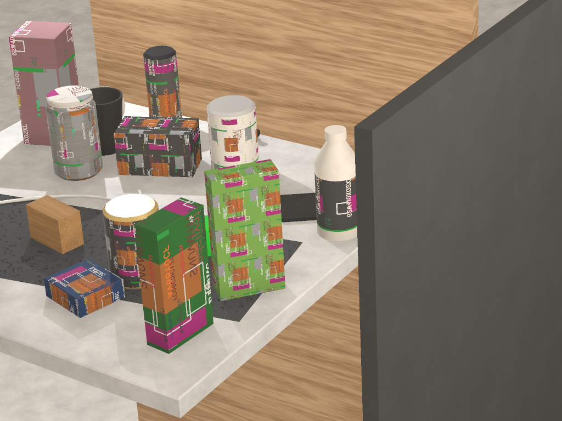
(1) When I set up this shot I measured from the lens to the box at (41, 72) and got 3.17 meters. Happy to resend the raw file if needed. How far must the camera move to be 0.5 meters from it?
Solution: 2.67 meters
